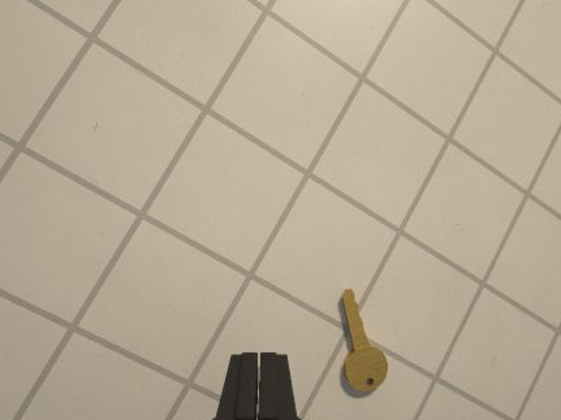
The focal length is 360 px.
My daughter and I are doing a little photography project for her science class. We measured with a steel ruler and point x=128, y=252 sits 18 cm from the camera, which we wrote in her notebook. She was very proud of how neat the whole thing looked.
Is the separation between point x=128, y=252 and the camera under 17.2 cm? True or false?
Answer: False.
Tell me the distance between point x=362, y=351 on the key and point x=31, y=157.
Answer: 19.8 cm.
